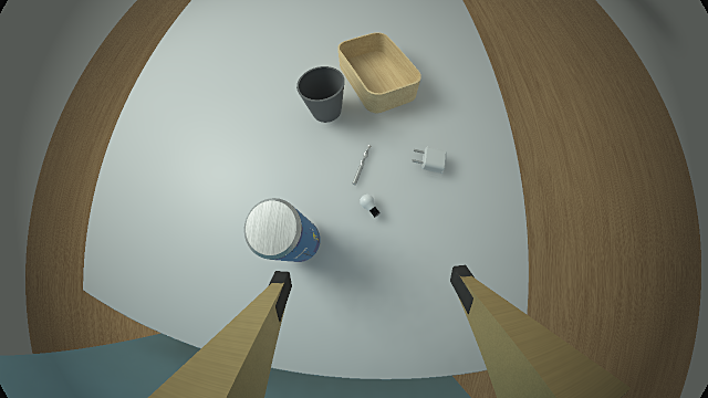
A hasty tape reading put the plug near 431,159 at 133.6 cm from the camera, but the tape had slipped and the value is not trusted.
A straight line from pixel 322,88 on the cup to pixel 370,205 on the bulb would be 22 cm long.
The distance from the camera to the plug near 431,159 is 36.6 cm.
